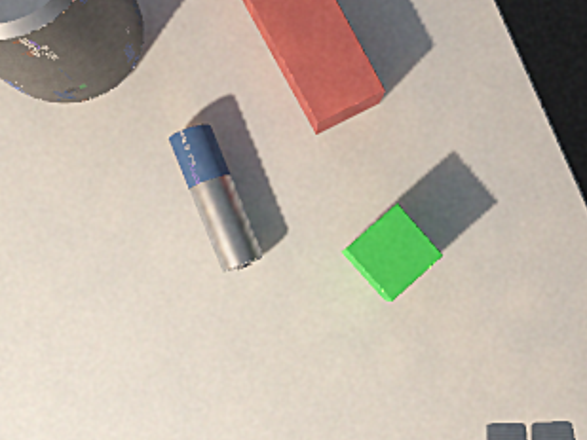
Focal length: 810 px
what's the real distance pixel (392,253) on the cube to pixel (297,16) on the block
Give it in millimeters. The 3D distance between pixel (392,253) on the cube and pixel (297,16) on the block comes to 123 mm.
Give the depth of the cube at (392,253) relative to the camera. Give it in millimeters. The distance between the lens and the cube at (392,253) is 389 mm.
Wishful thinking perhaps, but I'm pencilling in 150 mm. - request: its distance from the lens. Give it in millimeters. Relative to the camera, the cube at (392,253) sits at a depth of 389 mm.
